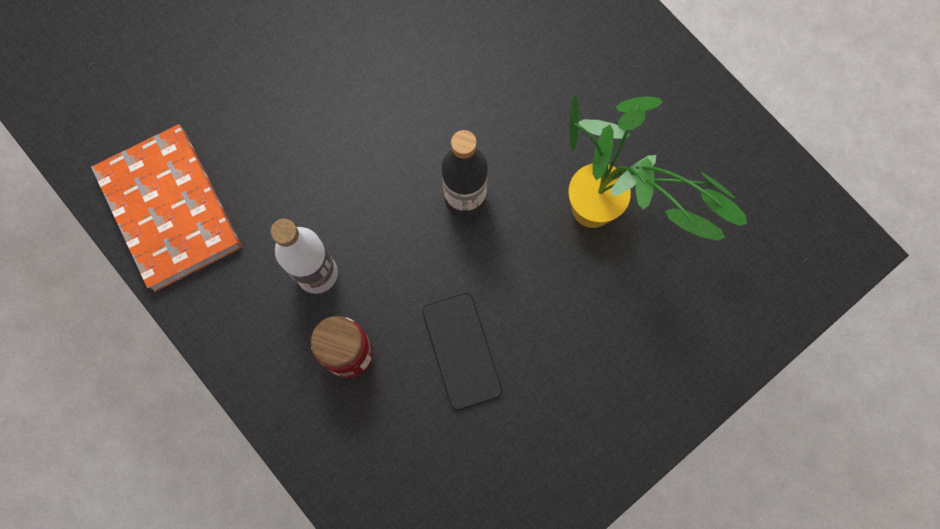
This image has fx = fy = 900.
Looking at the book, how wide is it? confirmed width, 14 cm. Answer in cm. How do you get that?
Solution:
True size = 14.0 cm (as stated)
No estimate is needed, so the answer is 14.0 cm.
